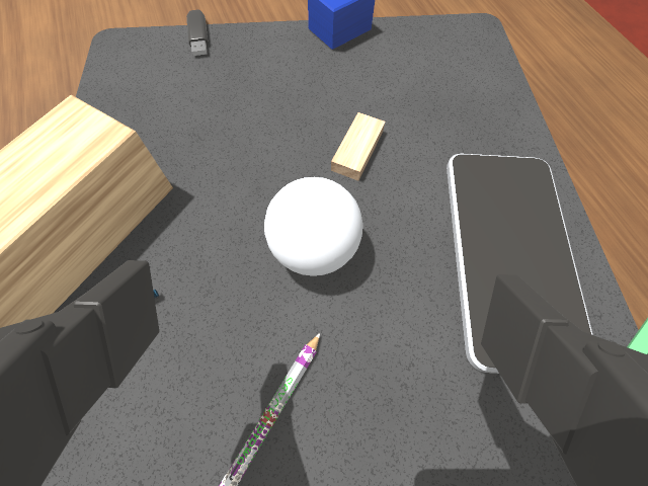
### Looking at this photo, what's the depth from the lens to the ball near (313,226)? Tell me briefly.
Depth: 180 mm.

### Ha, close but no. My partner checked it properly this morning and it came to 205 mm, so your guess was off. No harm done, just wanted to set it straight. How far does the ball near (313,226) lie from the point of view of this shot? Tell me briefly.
The depth is 205 mm.

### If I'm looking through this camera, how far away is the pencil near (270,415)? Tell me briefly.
The depth is 211 mm.

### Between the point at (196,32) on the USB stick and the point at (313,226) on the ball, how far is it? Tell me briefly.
271 mm

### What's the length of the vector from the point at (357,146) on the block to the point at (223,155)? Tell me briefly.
Straight line: 113 mm.

